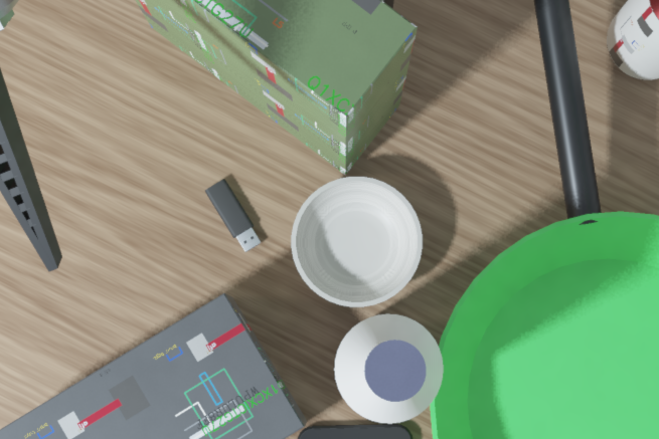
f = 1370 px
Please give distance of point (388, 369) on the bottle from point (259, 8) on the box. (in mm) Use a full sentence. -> The Euclidean distance from point (388, 369) on the bottle to point (259, 8) on the box measures 192 mm.
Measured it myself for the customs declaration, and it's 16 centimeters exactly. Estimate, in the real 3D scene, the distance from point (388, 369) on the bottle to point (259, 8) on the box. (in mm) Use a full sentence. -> The Euclidean distance from point (388, 369) on the bottle to point (259, 8) on the box measures 160 mm.
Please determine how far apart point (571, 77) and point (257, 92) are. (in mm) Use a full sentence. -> A straight line from point (571, 77) to point (257, 92) would be 163 mm long.
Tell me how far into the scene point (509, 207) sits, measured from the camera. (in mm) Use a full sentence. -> The camera is separated from point (509, 207) by 751 mm.
